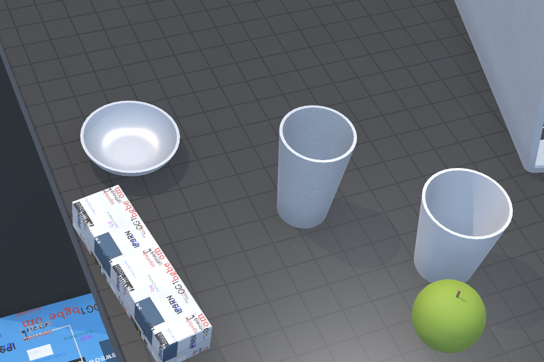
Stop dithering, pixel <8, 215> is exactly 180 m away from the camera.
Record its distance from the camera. About 180.4 centimeters, going by the photo. Is 180 m a typo?
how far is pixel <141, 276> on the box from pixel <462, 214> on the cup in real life 32.1 centimeters
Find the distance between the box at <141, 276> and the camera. 96.1 centimeters
